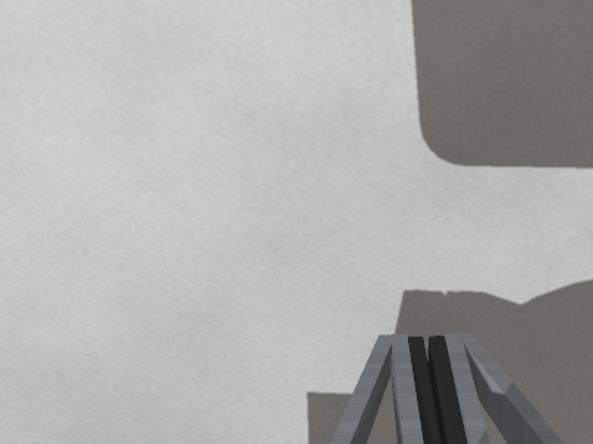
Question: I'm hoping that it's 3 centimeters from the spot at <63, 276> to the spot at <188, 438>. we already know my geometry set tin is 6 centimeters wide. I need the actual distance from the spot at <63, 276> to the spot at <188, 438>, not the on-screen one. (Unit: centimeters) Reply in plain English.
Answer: About 3.4cm.

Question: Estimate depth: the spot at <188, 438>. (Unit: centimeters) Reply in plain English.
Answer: Approximately 13cm.

